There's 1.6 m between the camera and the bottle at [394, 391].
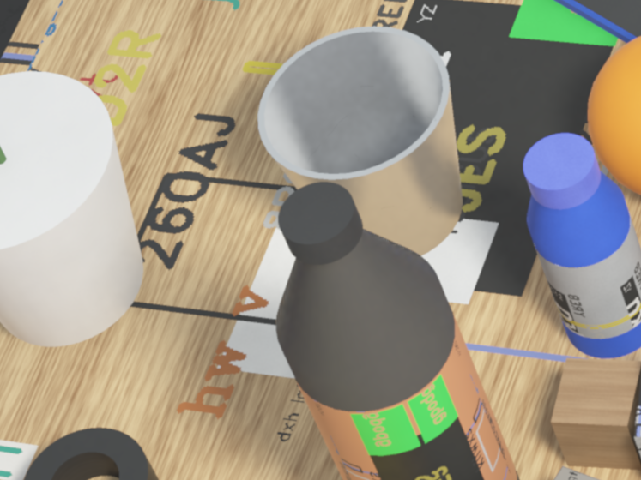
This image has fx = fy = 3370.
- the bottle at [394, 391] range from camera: 1.6 m
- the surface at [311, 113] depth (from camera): 1.9 m
